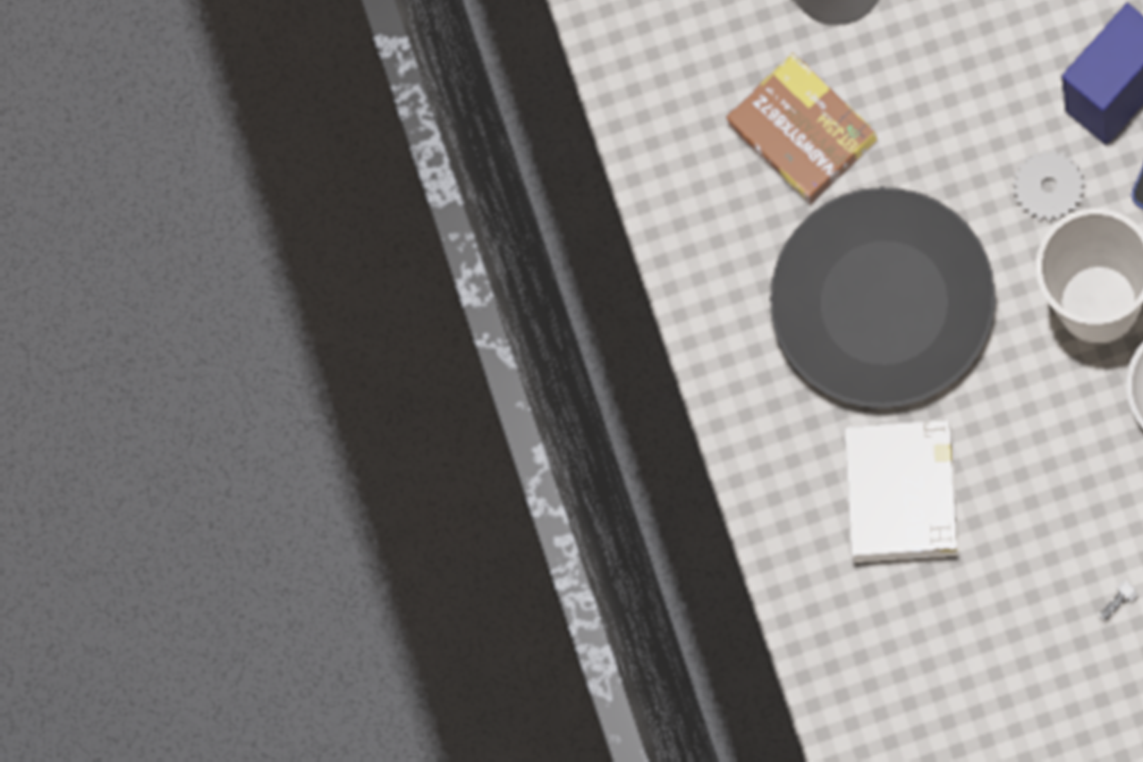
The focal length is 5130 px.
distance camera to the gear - 368 cm.
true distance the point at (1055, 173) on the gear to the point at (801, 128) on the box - 19 cm.
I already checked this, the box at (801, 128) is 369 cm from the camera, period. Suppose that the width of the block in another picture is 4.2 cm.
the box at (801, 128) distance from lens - 369 cm.
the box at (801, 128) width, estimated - 9 cm.
